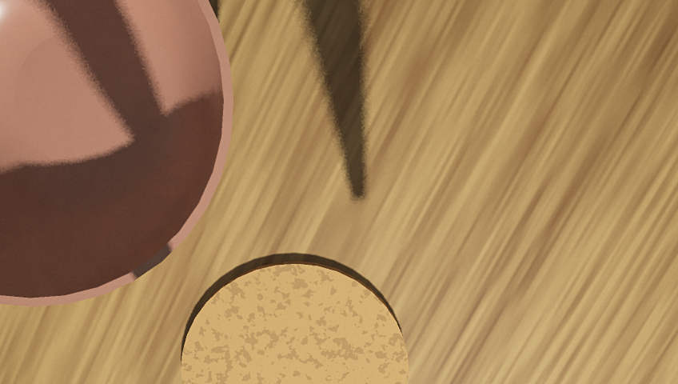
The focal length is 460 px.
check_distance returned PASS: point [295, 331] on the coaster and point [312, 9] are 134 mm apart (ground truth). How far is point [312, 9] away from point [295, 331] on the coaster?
I get 134 mm.
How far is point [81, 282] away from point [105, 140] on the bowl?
60 mm
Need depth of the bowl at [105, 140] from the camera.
The depth is 186 mm.
